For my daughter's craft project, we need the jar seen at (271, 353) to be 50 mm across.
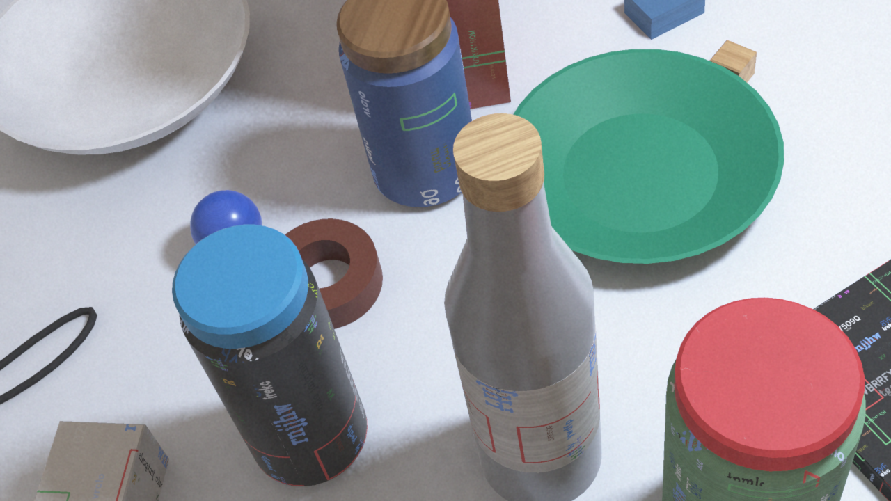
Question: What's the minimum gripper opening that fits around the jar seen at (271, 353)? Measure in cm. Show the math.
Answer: Depth ≈ 53.3 cm
Edges: (213, 385), (333, 325)
Apparent size = sqrt((333 - 213)^2 + (385 - 325)^2) = 134 px
Focal length ≈ 1230 px
True size = depth * apparent size / focal length = 53.3 * 134 / 1230 = 5.8 cm
